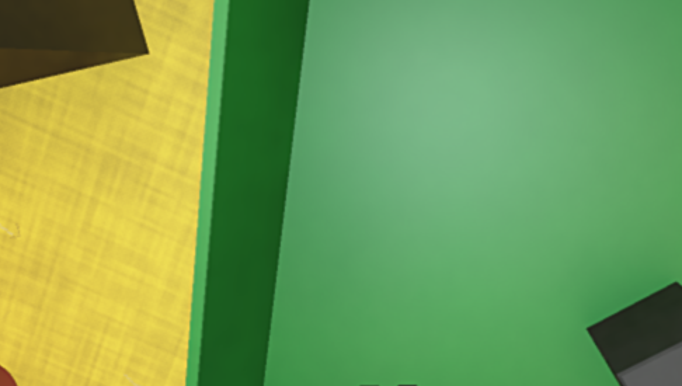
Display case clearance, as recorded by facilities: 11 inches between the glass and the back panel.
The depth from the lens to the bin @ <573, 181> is 7.3 inches.
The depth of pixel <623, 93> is 7.1 inches.
